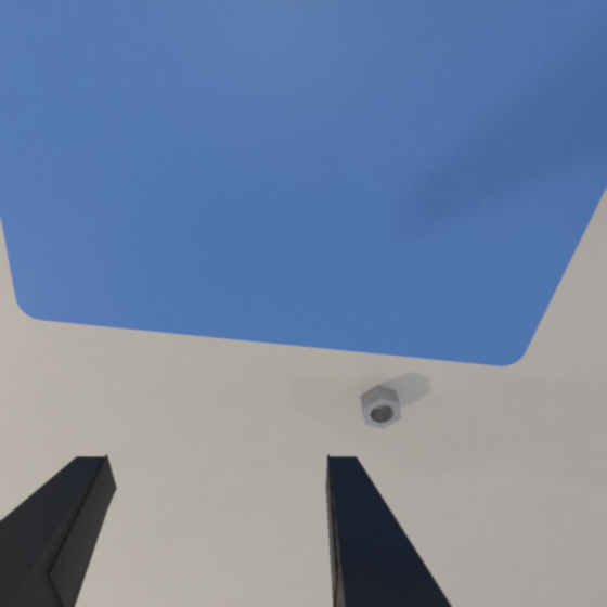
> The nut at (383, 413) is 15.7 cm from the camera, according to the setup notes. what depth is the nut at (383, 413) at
15.7 cm.
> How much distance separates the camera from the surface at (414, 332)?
14.3 cm.
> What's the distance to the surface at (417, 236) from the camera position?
12.7 cm.
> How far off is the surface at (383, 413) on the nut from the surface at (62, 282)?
11.1 cm.
